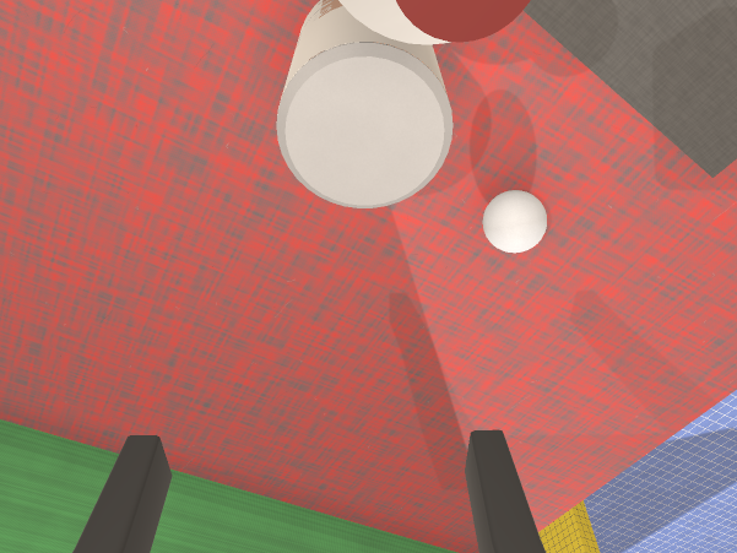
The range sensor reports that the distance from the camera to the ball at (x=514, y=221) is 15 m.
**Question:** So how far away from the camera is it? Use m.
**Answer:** That 15 m doesn't fit this picture. I'd estimate 0.36 m.

